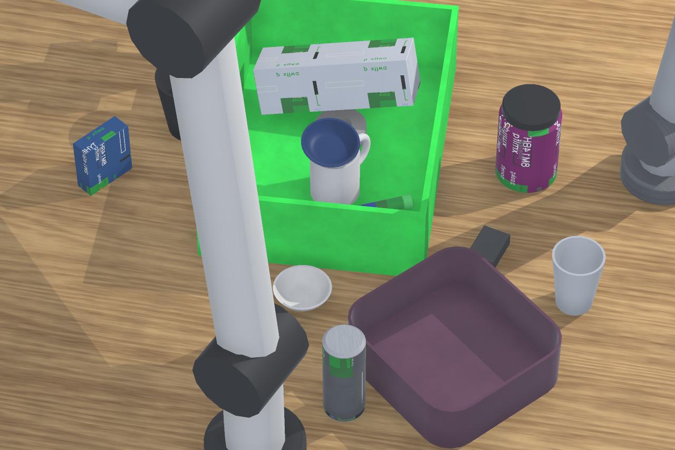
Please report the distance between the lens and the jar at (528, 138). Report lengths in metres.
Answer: about 3.17 meters
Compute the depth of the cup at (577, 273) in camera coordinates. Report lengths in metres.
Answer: about 3.12 meters
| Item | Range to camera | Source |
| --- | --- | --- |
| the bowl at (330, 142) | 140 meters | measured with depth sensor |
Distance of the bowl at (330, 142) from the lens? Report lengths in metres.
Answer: 140 meters can't be right. It looks like about 3.21 meters.
